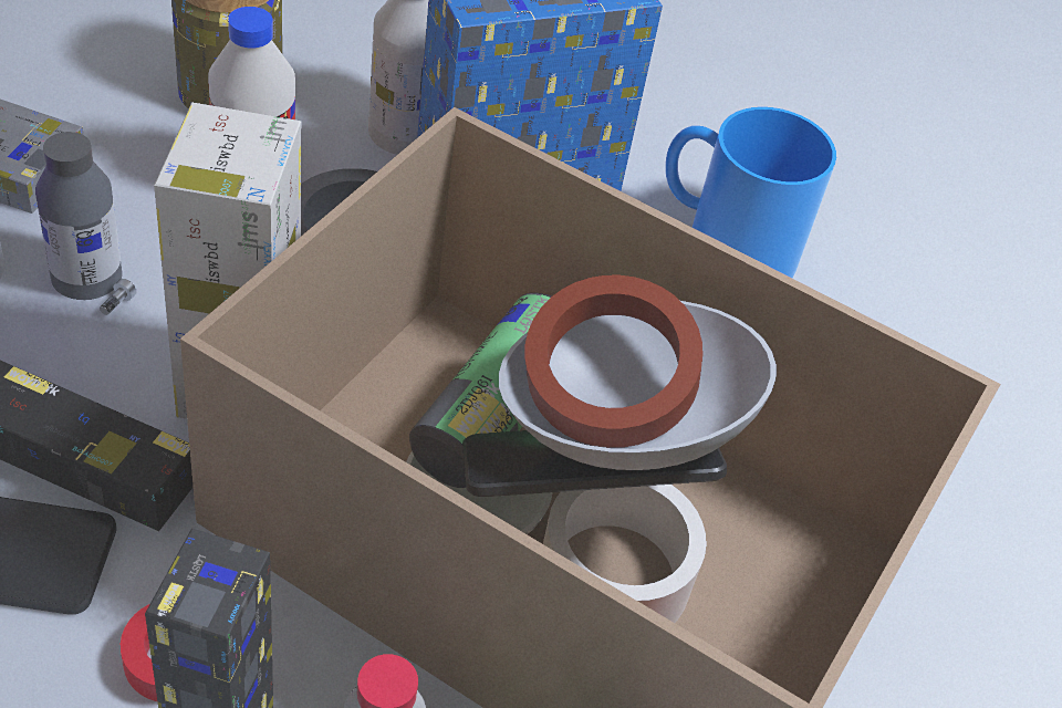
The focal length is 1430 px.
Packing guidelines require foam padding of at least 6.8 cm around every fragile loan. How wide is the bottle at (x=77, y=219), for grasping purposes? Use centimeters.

4.8

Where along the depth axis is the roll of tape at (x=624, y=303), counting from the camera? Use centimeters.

84.5

